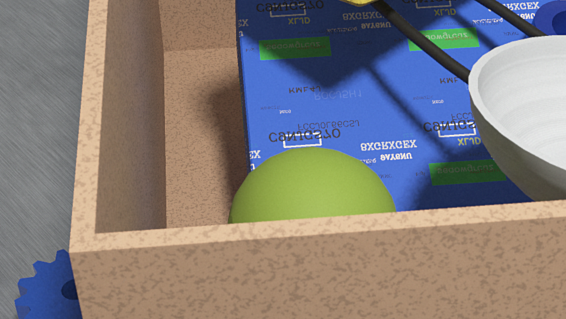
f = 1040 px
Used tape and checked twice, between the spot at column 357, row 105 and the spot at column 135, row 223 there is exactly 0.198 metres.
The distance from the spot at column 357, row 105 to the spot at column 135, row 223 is 0.198 metres.
